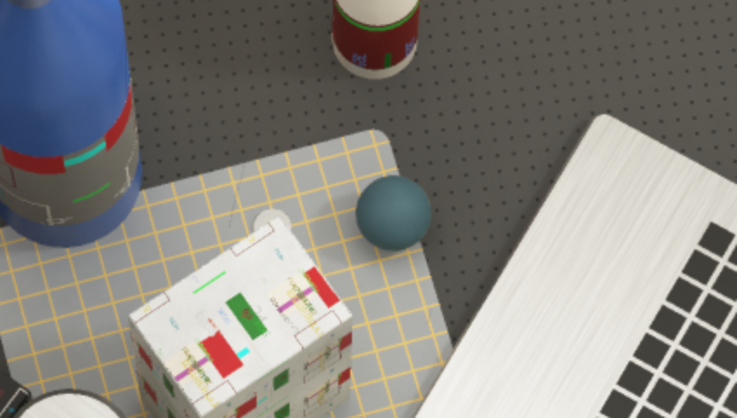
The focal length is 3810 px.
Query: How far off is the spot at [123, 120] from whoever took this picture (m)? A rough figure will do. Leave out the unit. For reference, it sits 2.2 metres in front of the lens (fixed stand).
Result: 2.2
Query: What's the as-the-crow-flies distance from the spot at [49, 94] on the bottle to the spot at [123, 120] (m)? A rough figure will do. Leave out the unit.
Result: 0.1
